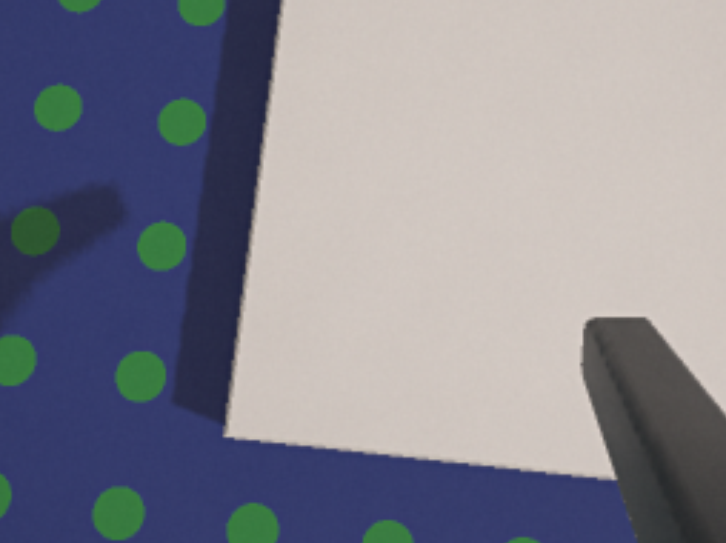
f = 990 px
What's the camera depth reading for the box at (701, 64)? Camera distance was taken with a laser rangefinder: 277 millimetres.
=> 277 millimetres
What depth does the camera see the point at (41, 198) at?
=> 307 millimetres
